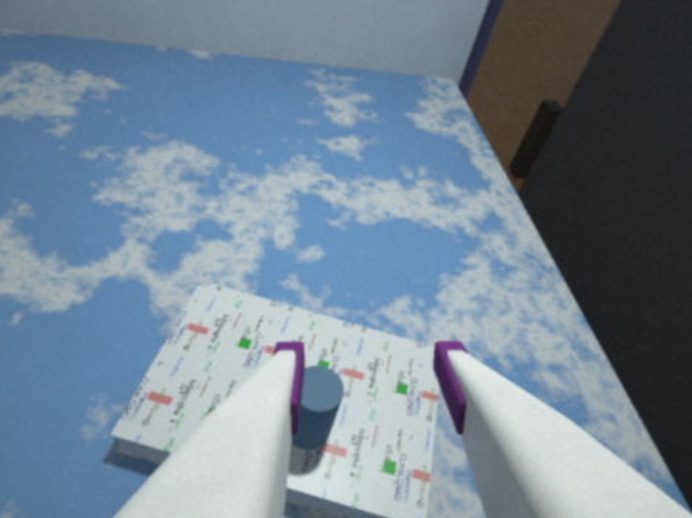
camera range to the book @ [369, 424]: 0.318 m.
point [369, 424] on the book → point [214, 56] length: 0.589 m.
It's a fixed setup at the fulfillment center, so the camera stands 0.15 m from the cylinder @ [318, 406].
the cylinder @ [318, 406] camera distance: 0.15 m.
